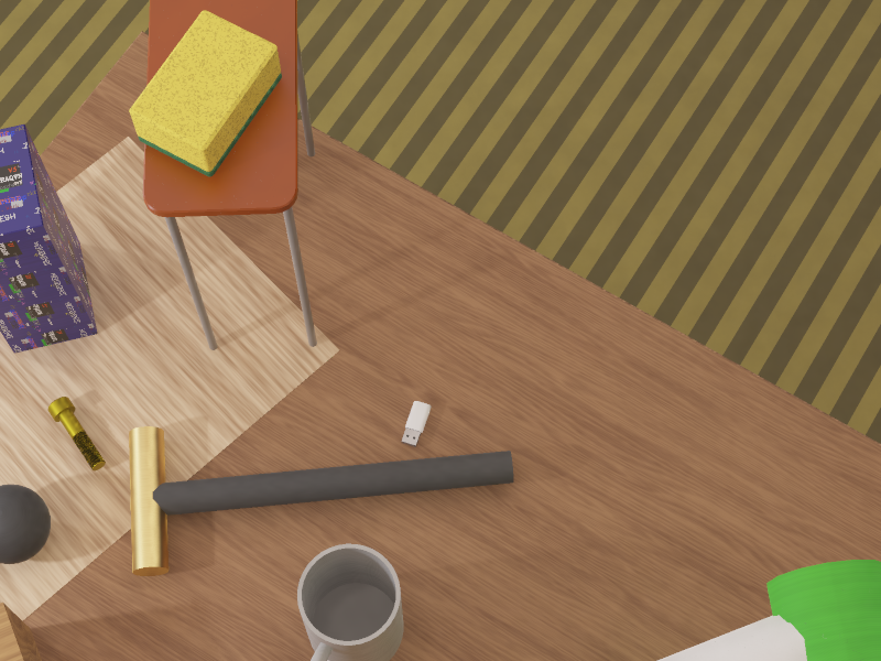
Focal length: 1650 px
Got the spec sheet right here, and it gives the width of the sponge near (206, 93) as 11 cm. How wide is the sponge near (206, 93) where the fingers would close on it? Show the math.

Physical span = 11.0 cm, as given
No estimate is needed, so the answer is 11.0 cm.
